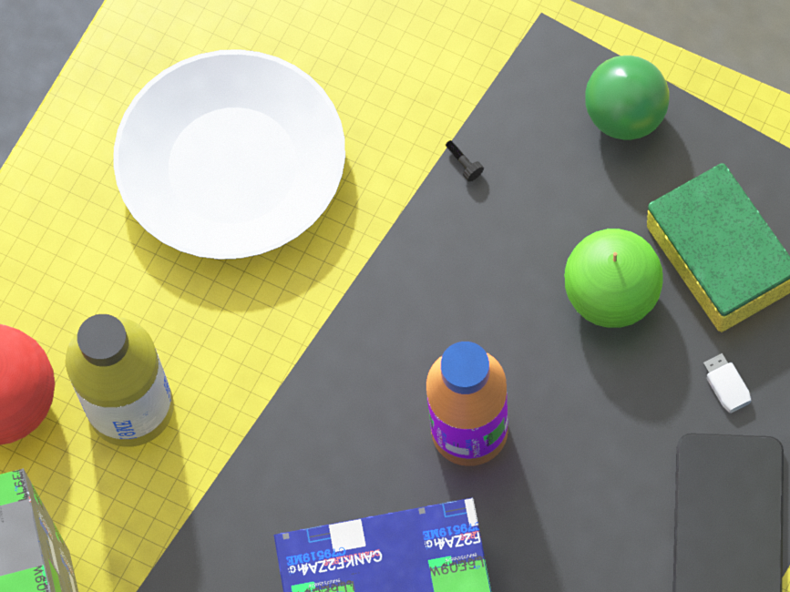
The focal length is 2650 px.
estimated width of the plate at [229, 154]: 0.15 m
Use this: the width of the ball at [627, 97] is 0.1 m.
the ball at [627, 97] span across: 0.1 m
